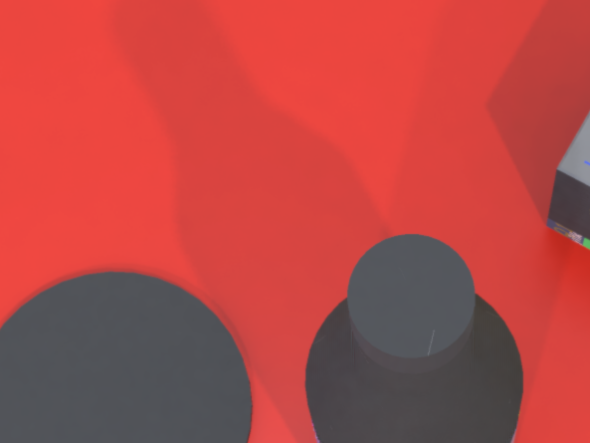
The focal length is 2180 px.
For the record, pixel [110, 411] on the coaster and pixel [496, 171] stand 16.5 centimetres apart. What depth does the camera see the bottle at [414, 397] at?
roughly 57.6 centimetres
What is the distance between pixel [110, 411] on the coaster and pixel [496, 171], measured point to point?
16.5 centimetres
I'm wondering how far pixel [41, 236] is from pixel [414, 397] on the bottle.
roughly 26.1 centimetres
